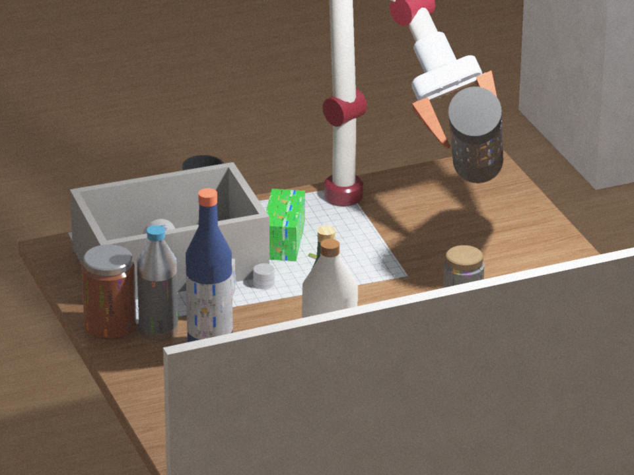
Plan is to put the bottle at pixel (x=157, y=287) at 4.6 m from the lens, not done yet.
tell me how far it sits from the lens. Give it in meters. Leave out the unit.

4.79

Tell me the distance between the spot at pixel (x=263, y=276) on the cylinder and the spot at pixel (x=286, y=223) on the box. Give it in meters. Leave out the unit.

0.12

